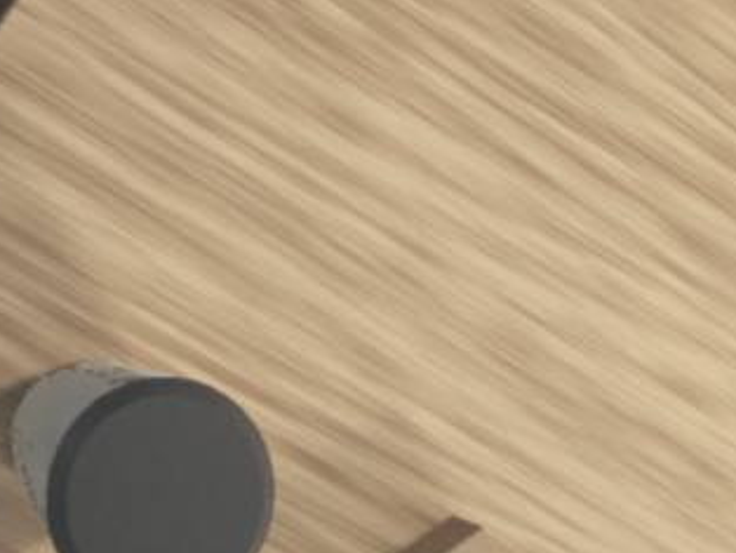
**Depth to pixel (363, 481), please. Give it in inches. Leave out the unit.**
15.1

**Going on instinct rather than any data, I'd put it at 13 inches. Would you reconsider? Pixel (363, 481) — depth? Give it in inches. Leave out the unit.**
15.1

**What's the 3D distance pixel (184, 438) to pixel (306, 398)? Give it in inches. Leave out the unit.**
6.1

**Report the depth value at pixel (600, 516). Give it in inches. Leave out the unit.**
16.7

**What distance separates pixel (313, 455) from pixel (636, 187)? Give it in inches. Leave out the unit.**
7.1

